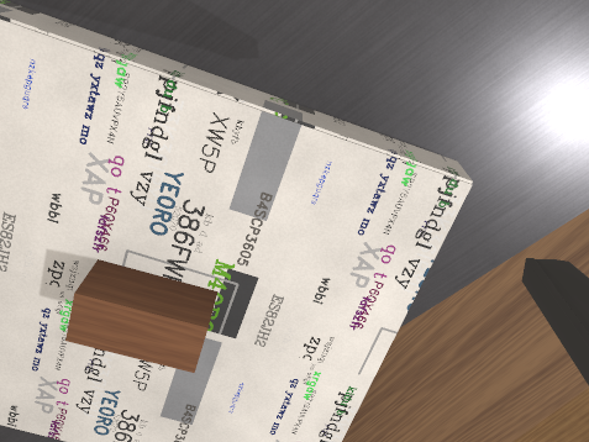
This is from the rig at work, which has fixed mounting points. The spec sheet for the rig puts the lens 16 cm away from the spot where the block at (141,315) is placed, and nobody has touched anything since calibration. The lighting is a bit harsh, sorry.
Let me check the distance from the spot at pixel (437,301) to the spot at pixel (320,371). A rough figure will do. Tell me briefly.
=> Straight line: 5 cm.
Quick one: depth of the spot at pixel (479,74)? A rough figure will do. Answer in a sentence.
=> The depth is 17 cm.
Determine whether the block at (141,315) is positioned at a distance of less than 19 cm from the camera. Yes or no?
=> Yes.
